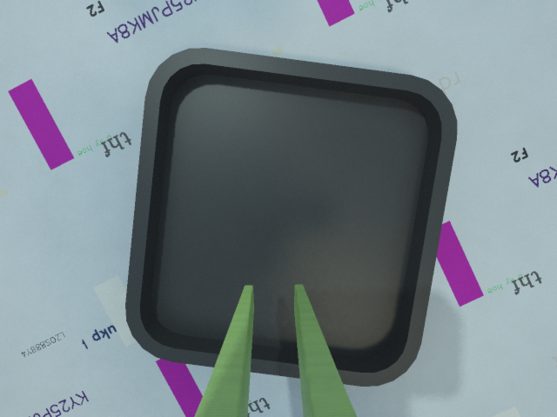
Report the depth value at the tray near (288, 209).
Roughly 15.5 cm.

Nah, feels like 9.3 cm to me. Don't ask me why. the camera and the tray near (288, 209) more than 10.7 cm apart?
Yes.

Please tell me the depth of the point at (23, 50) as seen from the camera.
Roughly 15.3 cm.

